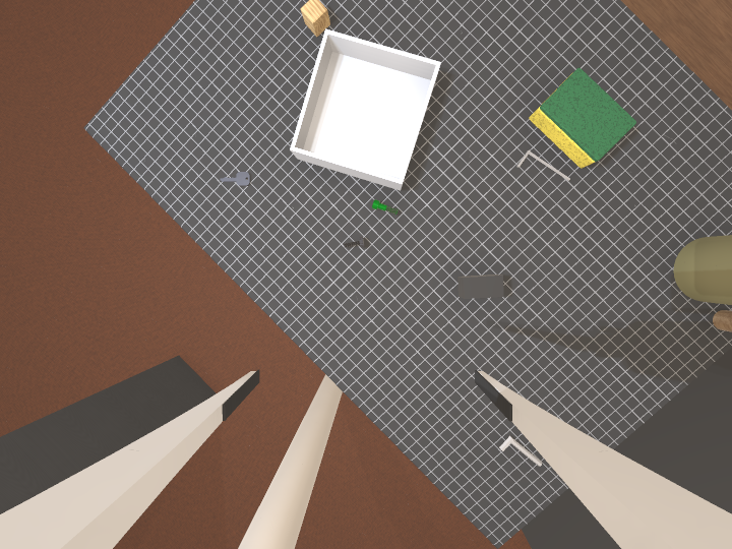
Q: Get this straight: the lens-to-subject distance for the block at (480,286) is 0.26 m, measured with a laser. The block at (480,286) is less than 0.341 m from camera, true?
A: Yes
